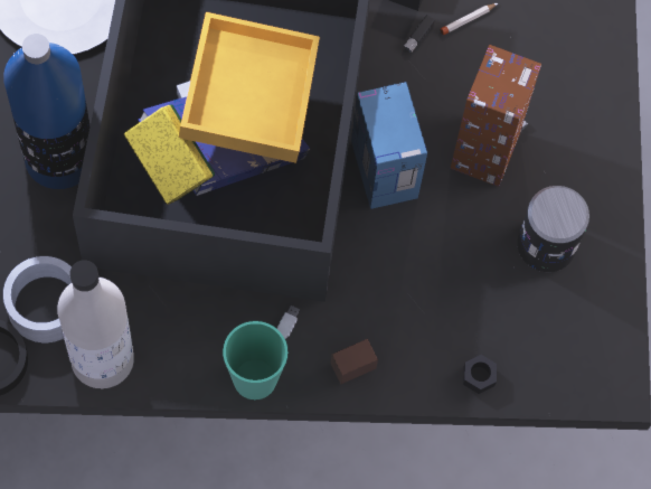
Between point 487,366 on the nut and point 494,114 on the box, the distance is 1 foot.
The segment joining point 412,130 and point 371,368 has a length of 1 foot.
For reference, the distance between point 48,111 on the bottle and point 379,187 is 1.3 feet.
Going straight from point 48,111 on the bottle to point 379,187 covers 1.3 feet.
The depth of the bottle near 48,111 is 7.2 feet.
